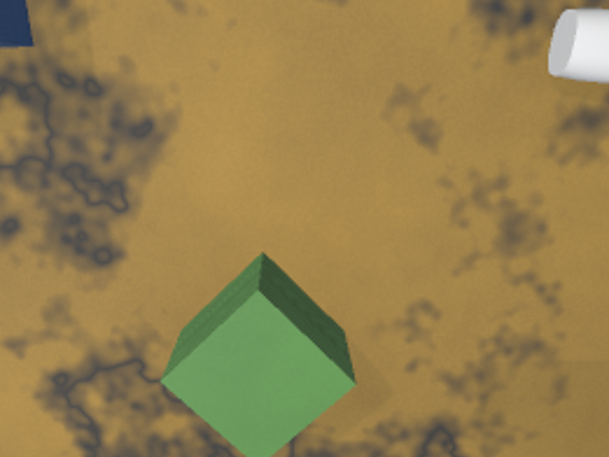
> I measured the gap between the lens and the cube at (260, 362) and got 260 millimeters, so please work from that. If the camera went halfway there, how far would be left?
130 millimeters
